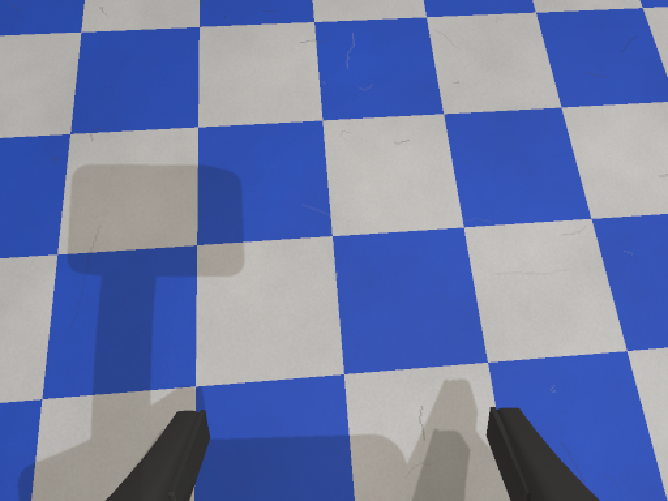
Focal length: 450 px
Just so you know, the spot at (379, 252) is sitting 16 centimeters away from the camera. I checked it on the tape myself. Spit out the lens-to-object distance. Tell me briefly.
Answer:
In camera coordinates, the spot at (379, 252) has a depth of 16 centimeters.
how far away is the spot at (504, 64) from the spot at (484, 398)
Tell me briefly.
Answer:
Measured in 3D, the distance from the spot at (484, 398) to the spot at (504, 64) is 13.2 centimeters.
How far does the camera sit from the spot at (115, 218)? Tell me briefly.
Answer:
The distance between the lens and the spot at (115, 218) is 16.1 centimeters.
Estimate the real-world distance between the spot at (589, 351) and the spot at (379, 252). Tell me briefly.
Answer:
Between the spot at (589, 351) and the spot at (379, 252), the distance is 7.7 centimeters.
